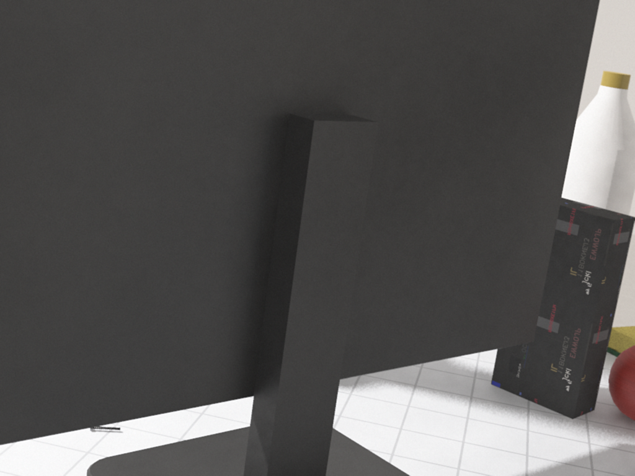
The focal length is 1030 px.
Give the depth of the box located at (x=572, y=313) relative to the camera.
The camera is 958 mm from the box located at (x=572, y=313).

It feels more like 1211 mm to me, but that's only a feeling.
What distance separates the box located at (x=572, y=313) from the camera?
958 mm or so.

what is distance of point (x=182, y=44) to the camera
Around 596 mm.

